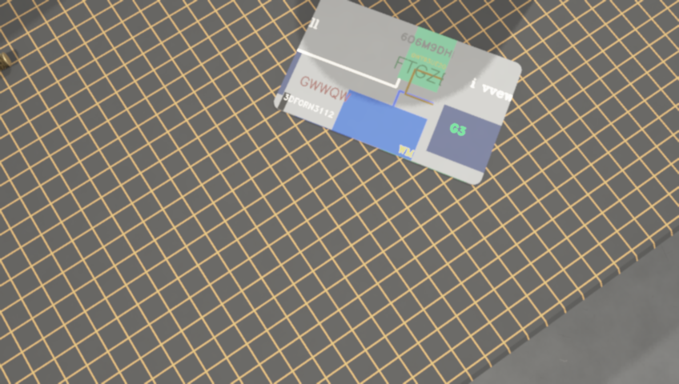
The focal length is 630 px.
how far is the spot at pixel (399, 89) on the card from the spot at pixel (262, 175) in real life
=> 6.4 centimeters
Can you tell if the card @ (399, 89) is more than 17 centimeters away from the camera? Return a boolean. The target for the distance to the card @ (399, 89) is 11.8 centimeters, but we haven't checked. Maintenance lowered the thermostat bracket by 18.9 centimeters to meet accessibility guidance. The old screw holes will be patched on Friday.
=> true
